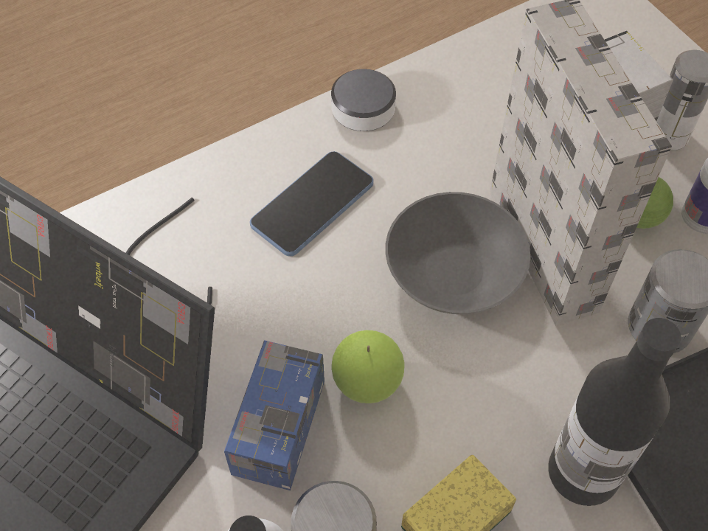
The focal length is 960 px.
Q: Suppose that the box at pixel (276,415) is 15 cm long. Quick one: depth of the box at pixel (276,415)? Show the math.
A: Actual size ≈ 15.0 cm (given)
Endpoints: (254, 480), (295, 348)
Apparent size = √((295 - 254)² + (480 - 348)²) = 138 px
Distance = focal length × actual size / apparent size = 960 × 15.0 / 138 = 104.3 cm
